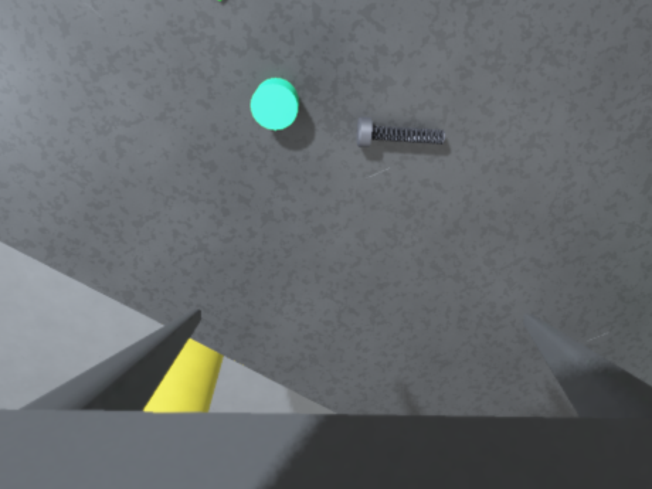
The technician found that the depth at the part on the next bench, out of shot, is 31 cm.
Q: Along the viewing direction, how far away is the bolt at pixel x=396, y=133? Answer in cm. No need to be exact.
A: 28 cm
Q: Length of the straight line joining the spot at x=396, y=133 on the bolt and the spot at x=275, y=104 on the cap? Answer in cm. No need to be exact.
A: 8 cm
